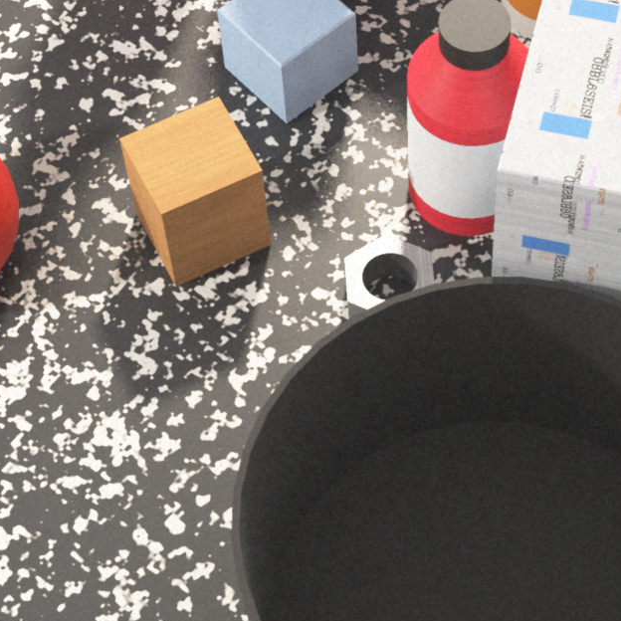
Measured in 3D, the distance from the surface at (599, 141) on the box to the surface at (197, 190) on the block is 20.5 cm.
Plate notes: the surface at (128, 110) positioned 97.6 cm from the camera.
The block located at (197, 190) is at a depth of 87.9 cm.
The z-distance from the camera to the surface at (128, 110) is 97.6 cm.
